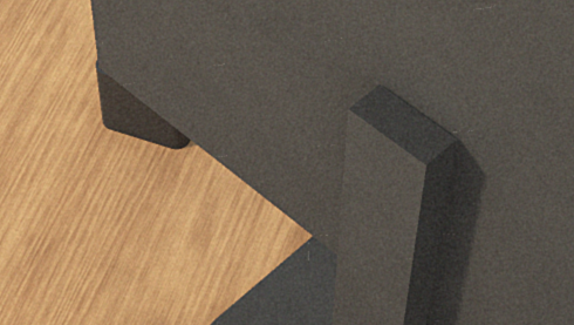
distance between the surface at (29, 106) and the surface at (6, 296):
177 mm
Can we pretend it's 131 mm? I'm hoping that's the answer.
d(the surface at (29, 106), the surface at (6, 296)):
177 mm
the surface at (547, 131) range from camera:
736 mm
